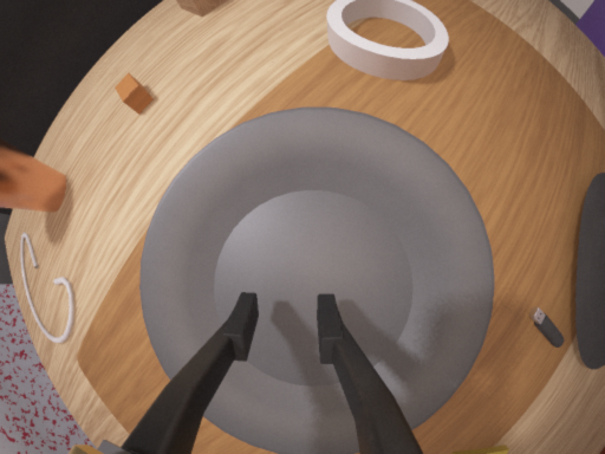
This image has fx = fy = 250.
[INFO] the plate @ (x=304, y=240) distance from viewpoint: 5.5 inches.
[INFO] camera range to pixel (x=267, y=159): 5.5 inches.
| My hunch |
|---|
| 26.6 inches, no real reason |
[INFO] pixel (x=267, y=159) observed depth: 5.5 inches.
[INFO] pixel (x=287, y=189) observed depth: 5.7 inches.
